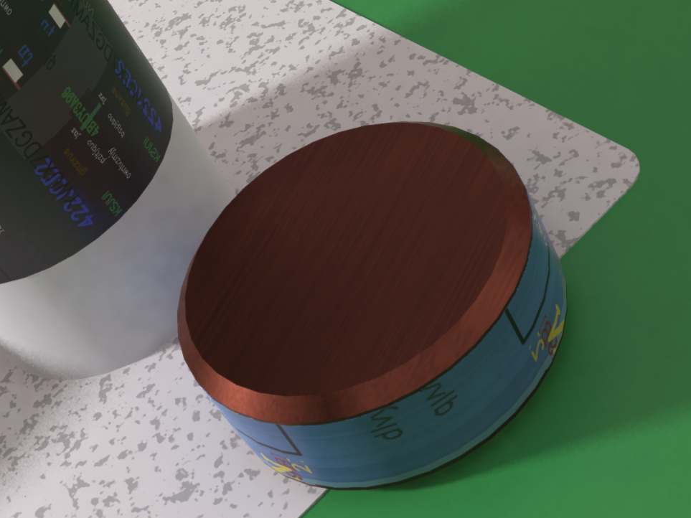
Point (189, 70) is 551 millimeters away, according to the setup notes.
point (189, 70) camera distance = 551 millimeters.
